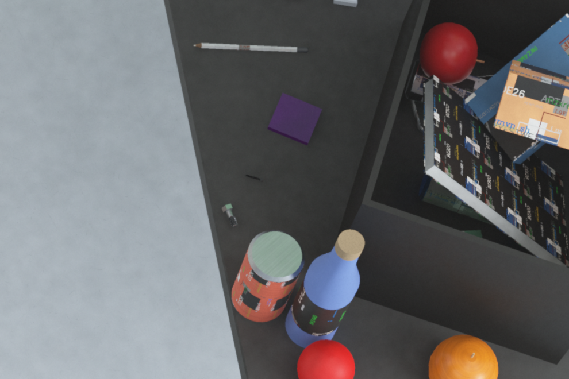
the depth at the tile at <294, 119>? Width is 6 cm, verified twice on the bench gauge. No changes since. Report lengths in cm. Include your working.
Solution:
Physical size = 6.0 cm (from the question)
Edges: (274, 110), (314, 127)
Apparent size = √((314 - 274)² + (127 - 110)²) = 43 px
Focal length ≈ 2130 px
Distance from the camera = focal length × physical size / apparent size = 2130 × 6.0 / 43 = 297.2 cm
